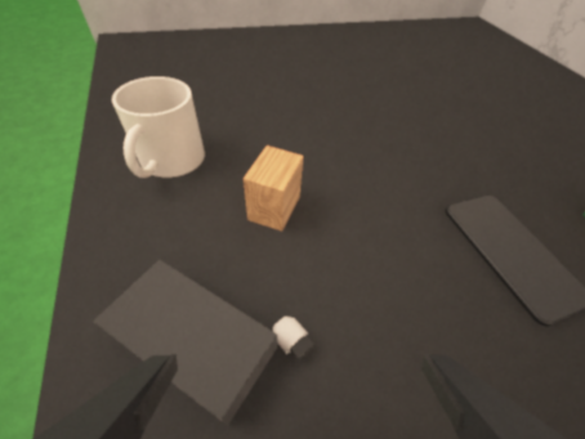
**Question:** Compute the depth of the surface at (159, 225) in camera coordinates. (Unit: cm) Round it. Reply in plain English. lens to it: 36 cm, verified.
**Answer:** Measured from the camera, the surface at (159, 225) is 36 cm away.

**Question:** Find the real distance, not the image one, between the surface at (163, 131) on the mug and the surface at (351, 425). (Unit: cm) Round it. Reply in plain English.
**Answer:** The direct distance between the surface at (163, 131) on the mug and the surface at (351, 425) works out to 36 cm.

